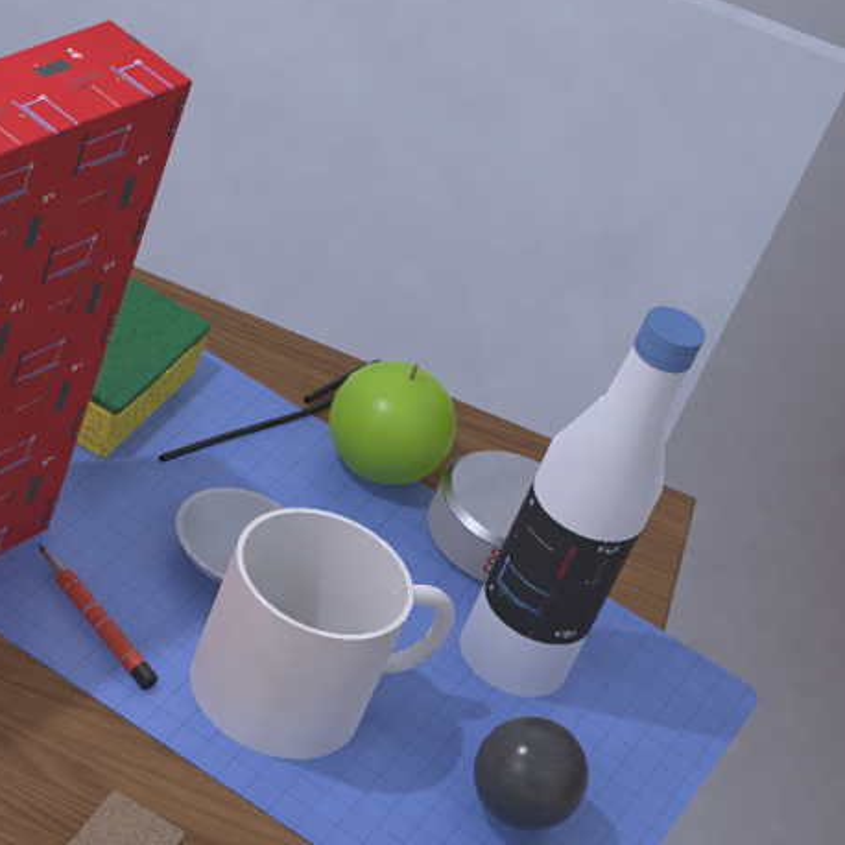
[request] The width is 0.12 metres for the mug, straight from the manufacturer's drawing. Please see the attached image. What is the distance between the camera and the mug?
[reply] 1.22 metres.
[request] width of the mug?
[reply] 0.12 metres.
